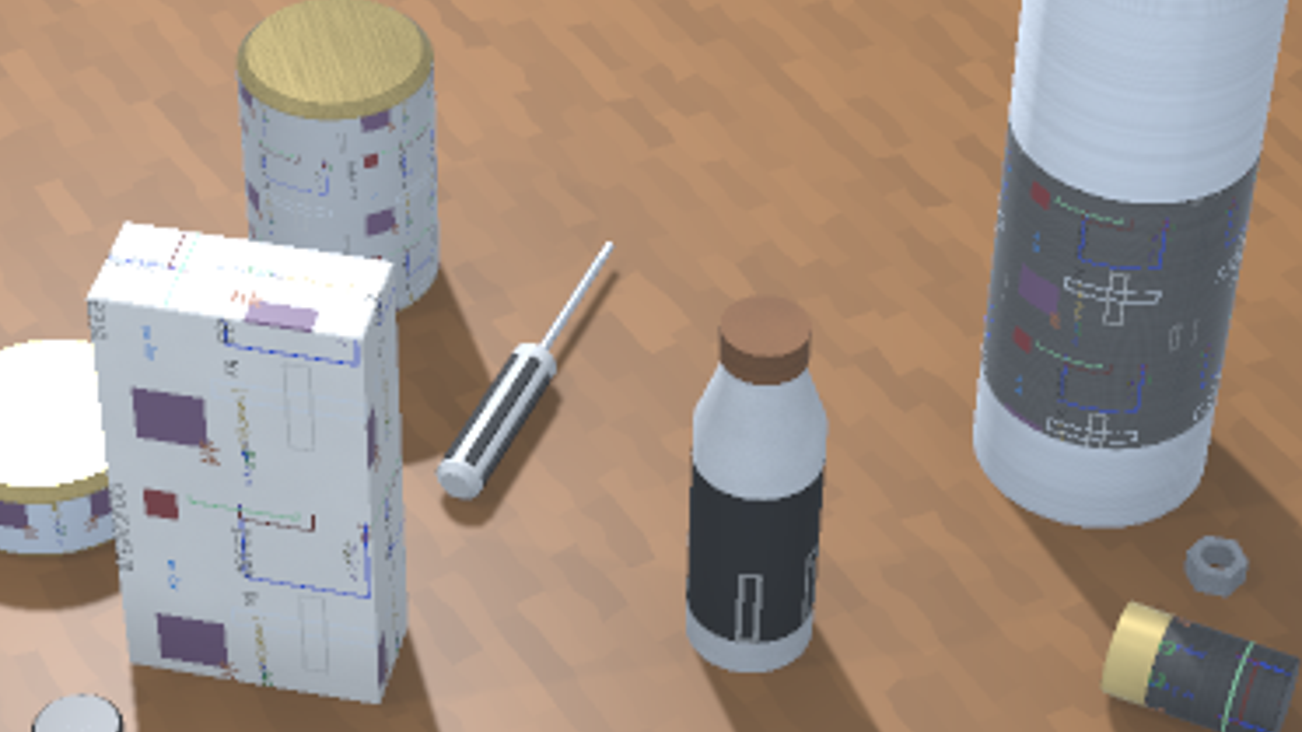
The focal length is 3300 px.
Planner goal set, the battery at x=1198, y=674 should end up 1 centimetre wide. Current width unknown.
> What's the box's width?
10 centimetres
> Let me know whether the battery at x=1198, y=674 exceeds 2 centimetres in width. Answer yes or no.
yes
